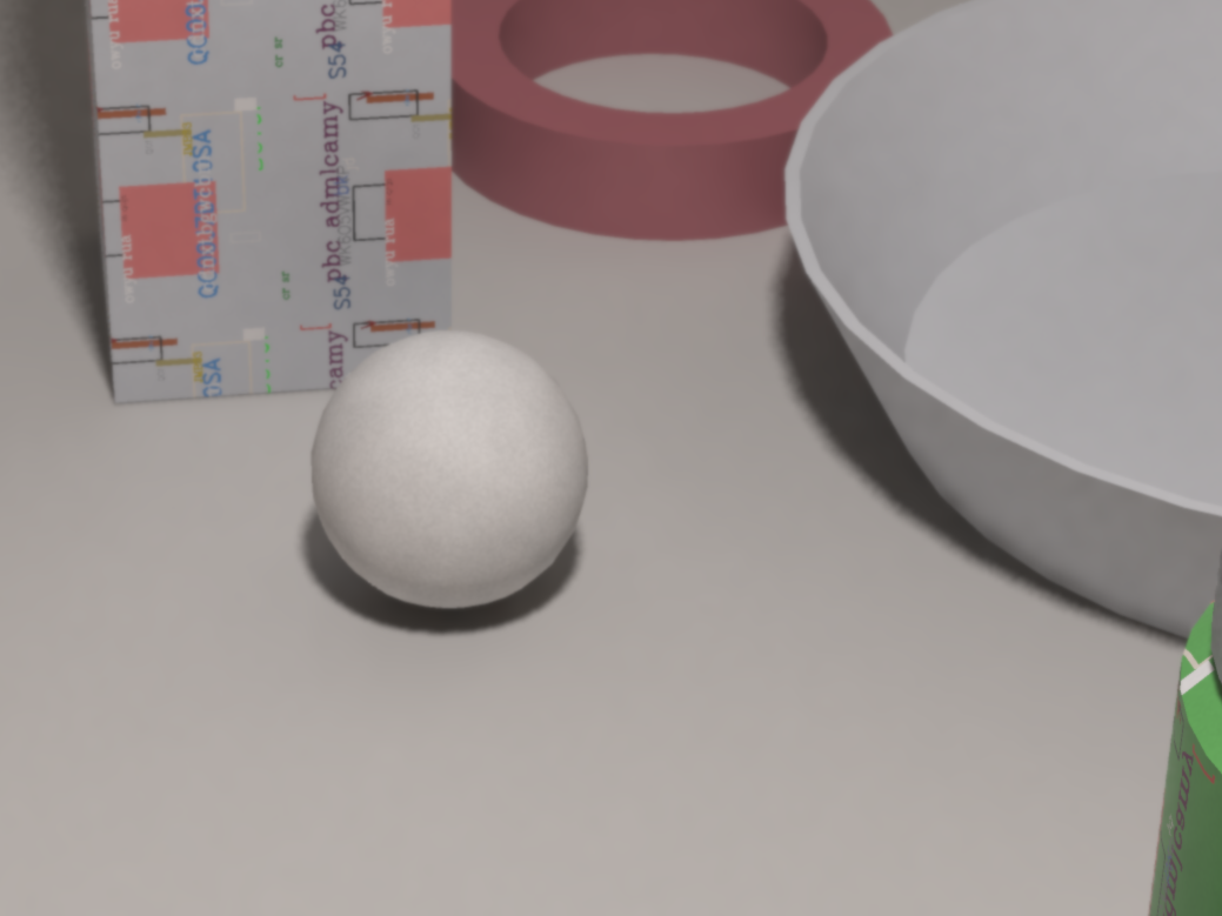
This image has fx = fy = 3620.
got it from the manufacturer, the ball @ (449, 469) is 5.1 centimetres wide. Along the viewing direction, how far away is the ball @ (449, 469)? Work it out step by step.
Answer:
True size ≈ 5.1 cm (given)
Opposite edges: (312, 469), (587, 469)
Apparent size = 587 − 312 = 275 px
Distance from the camera = focal length × true size ÷ apparent size = 3620 × 5.1 ÷ 275 = 67.1 cm
